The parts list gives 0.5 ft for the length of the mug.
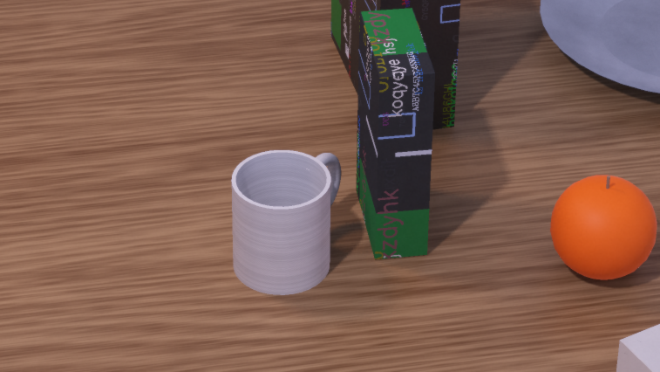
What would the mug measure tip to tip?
0.5 ft

